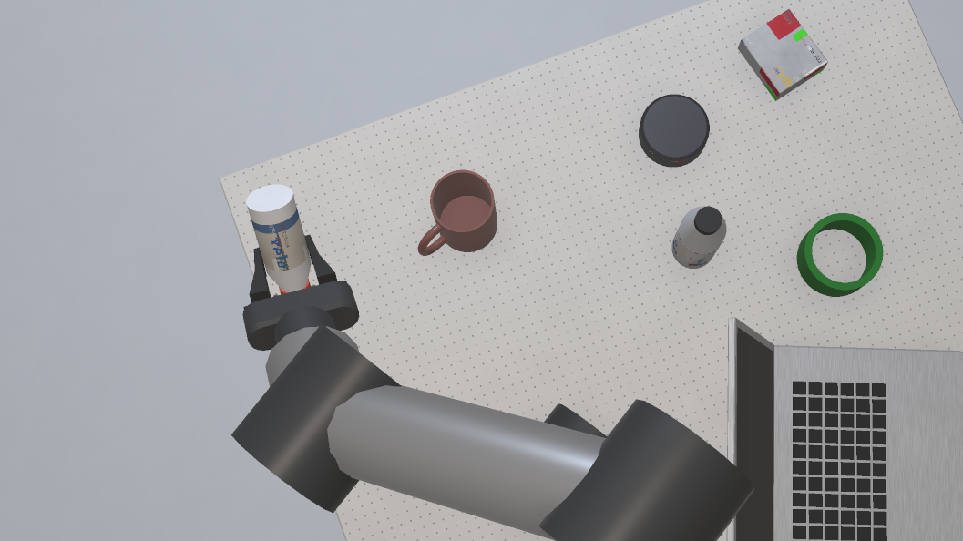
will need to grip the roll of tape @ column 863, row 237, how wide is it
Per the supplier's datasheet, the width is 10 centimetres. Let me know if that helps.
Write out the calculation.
Real size ≈ 10.0 cm, as given
There's nothing to calculate: the width is 10.0 cm.
